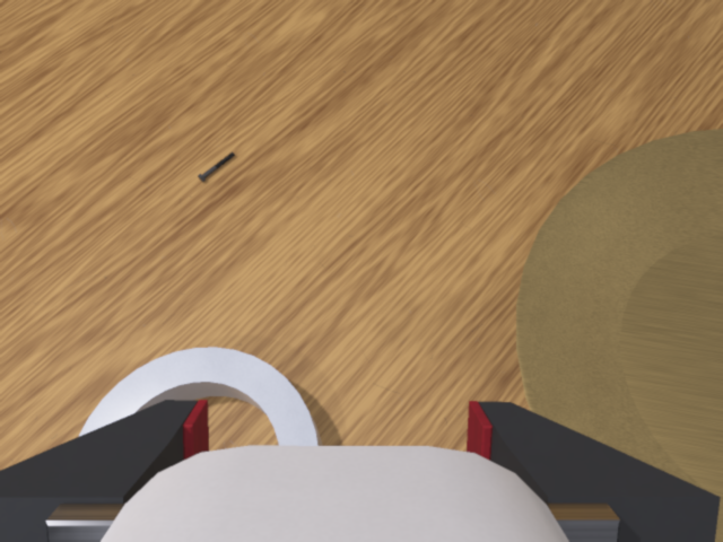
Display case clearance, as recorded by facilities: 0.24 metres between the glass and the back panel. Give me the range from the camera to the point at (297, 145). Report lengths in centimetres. 36.2 centimetres.
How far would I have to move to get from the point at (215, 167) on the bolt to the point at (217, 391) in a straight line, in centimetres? 13.8 centimetres.
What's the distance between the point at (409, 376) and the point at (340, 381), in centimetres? 3.4 centimetres.
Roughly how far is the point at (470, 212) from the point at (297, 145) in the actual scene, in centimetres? 11.3 centimetres.
